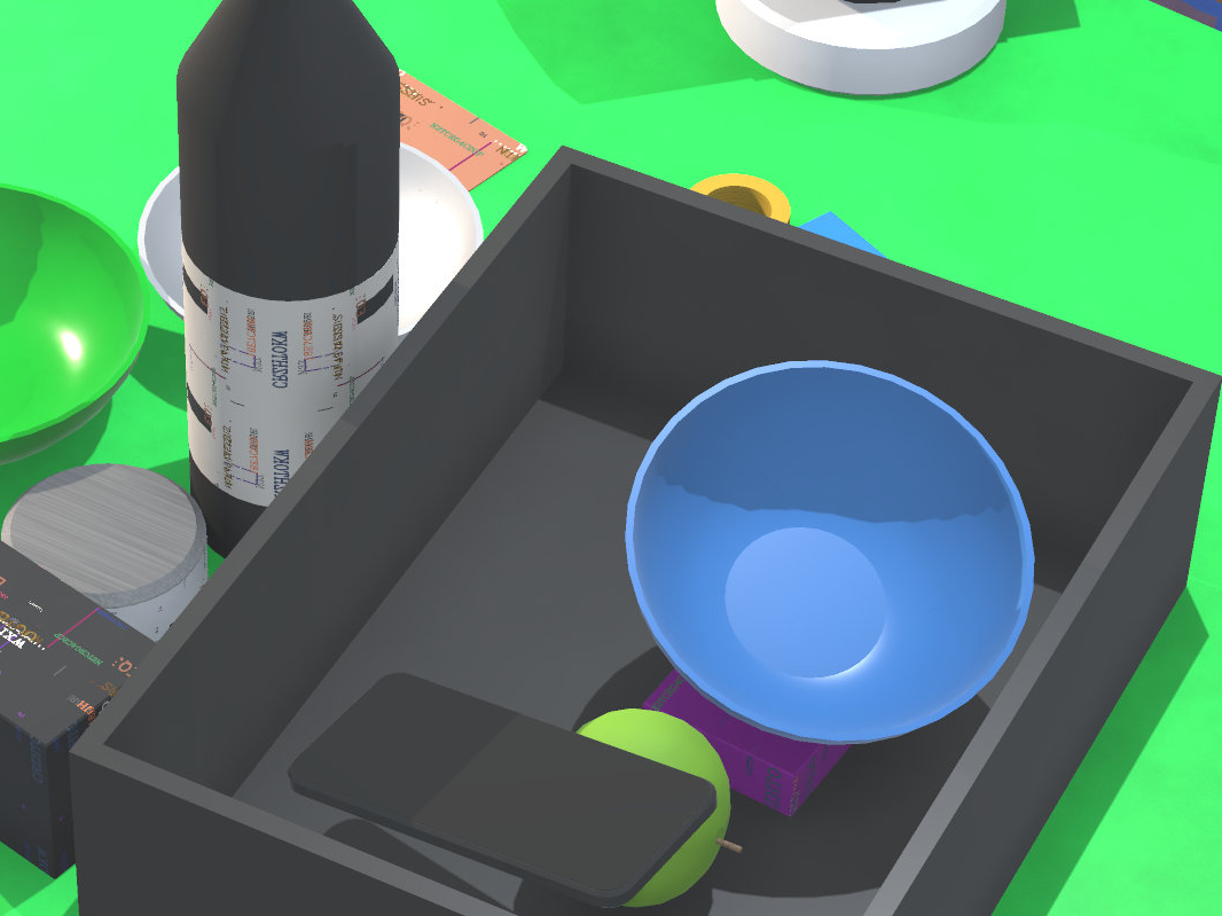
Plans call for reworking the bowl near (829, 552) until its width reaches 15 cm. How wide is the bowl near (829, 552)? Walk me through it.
Depth ≈ 184.2 cm
Edges: (642, 613), (1016, 488)
Size in pixels = sqrt((1016 - 642)^2 + (613 - 488)^2) = 394 px
Focal length ≈ 4640 px
Real size = depth * size in pixels / focal length = 184.2 * 394 / 4640 = 15.6 cm
